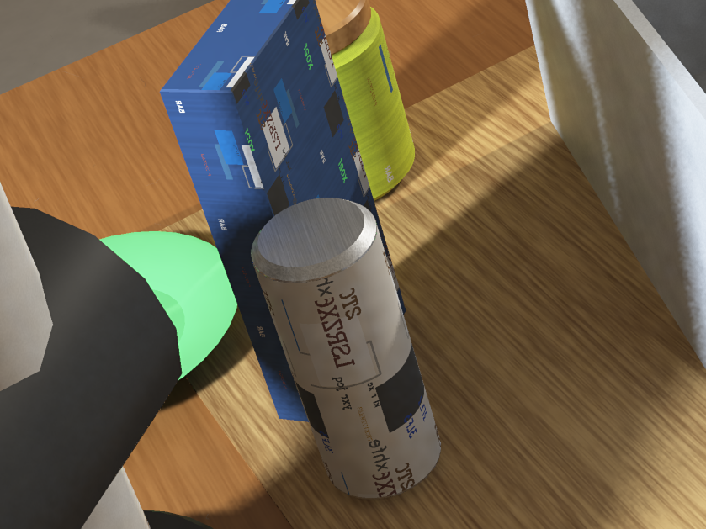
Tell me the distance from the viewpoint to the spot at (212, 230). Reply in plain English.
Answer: That's 775 millimetres.
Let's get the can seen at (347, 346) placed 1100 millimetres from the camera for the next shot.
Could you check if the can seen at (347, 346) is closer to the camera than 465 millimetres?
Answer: no
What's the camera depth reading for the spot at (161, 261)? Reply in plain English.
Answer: About 949 millimetres from the camera.
